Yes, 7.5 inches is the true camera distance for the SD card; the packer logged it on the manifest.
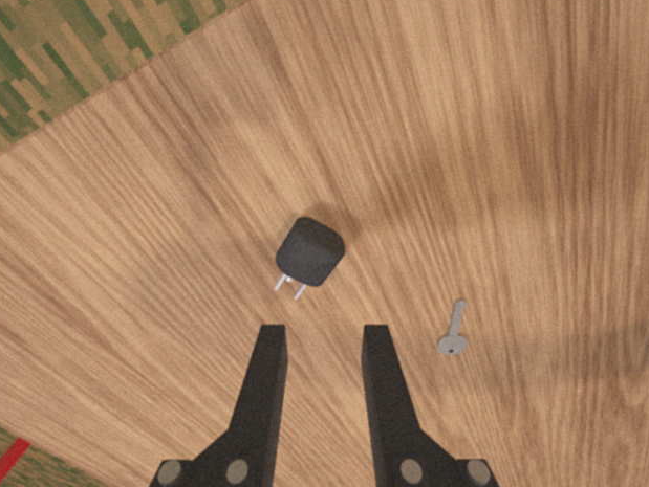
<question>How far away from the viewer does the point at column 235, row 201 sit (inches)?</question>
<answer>The camera is separated from the point at column 235, row 201 by 6.5 inches.</answer>
